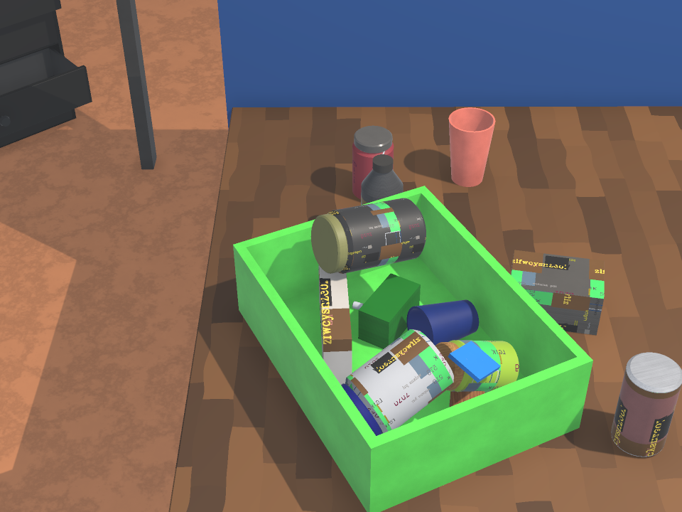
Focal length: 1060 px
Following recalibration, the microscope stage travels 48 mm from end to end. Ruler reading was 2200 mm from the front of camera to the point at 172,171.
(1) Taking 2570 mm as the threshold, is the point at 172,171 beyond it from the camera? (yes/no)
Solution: no
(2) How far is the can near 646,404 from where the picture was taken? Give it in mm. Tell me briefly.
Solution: It's 967 mm away.
